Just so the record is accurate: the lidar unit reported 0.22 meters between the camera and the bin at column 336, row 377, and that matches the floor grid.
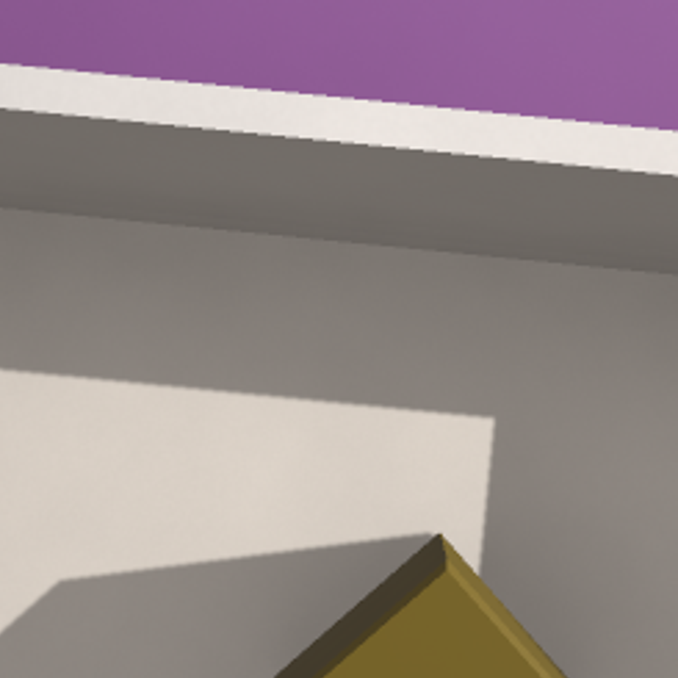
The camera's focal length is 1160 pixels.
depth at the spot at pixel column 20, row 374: 0.223 meters
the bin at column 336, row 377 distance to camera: 0.22 meters
